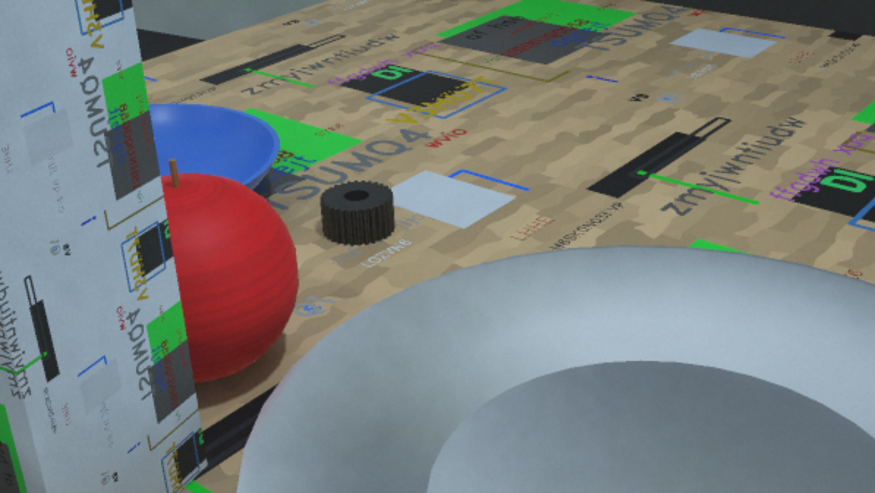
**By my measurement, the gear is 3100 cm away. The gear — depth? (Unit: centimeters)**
I think there's been a mix-up: it looks like 49.8 cm, not 3100 cm.

